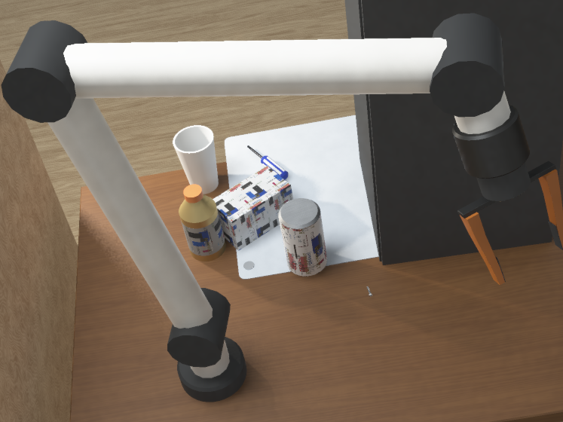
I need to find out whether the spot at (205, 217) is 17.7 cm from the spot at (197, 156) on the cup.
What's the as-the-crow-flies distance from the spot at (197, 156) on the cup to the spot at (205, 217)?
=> 14.8 cm
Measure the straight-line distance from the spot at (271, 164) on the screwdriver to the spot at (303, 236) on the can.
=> 27.6 cm
